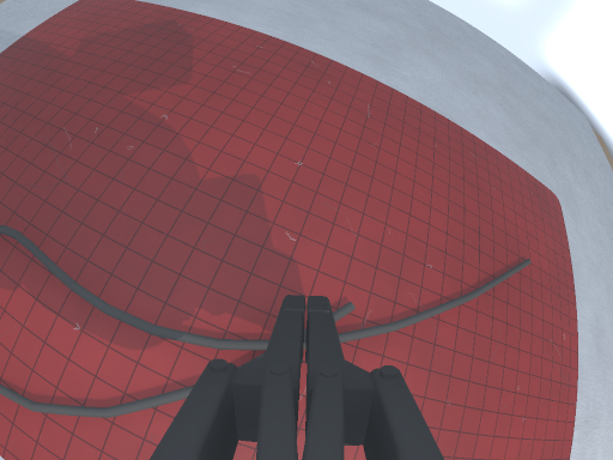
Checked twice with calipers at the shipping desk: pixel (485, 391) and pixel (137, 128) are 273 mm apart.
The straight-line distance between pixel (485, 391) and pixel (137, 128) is 273 mm.
